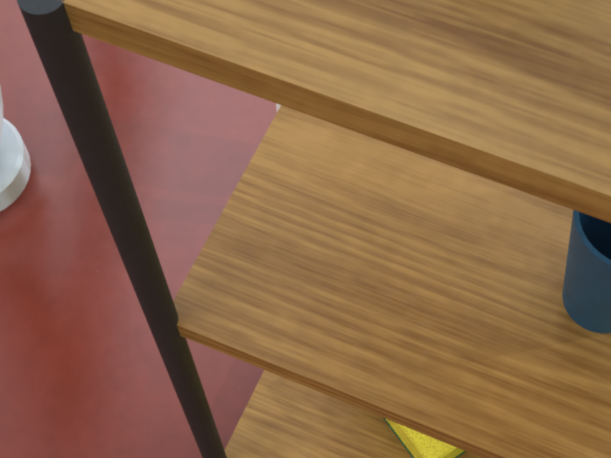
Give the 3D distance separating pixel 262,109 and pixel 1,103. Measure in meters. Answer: 0.257 meters
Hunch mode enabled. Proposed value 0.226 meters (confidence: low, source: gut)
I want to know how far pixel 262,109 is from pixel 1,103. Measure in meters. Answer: 0.257 meters
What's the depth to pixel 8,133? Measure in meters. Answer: 1.138 meters
